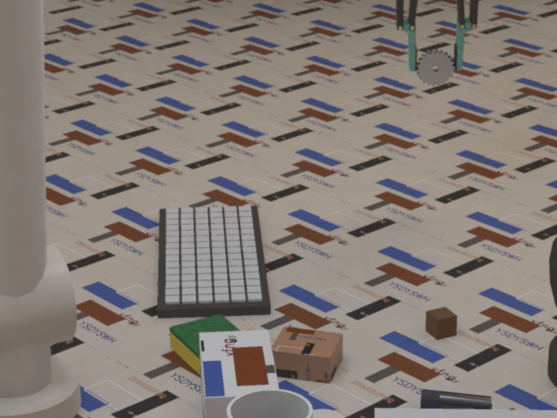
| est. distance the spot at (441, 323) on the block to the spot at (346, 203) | 0.41m |
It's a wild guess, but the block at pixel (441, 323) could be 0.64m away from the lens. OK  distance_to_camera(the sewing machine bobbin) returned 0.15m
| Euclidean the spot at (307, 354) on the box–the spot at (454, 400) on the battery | 0.16m |
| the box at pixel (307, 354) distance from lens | 1.61m |
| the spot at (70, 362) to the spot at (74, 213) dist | 0.42m |
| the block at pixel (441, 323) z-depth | 1.7m |
